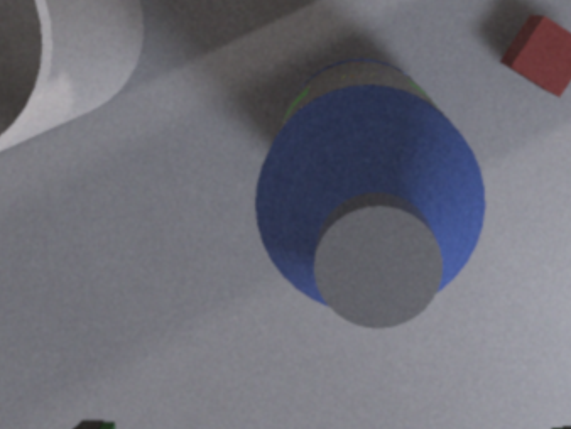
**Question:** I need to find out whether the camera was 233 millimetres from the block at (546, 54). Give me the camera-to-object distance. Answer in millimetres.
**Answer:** Looks like 310 millimetres.

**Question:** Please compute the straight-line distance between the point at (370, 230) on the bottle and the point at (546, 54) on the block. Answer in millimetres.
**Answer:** I get 176 millimetres.

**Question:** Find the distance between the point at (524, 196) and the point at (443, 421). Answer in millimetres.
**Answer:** The distance is about 121 millimetres.

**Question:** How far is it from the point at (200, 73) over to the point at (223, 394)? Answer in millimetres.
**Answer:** ~159 millimetres

